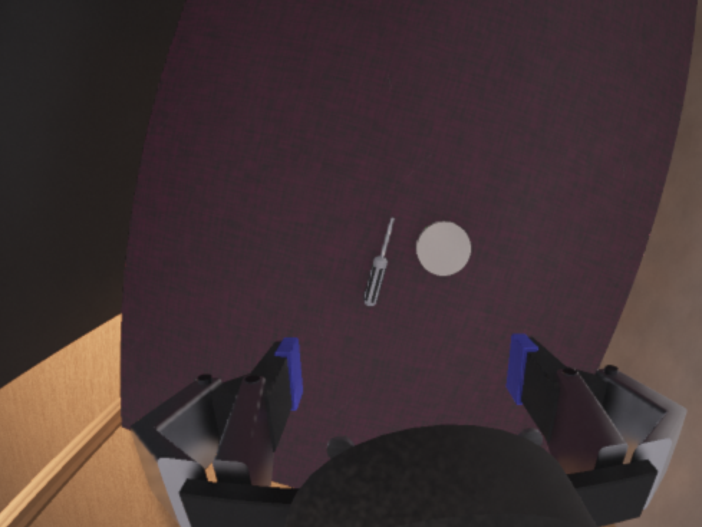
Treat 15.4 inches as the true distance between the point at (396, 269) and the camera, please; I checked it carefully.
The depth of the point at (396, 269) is 15.4 inches.
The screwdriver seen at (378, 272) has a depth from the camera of 15 inches.
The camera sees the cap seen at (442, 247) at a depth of 14.6 inches.
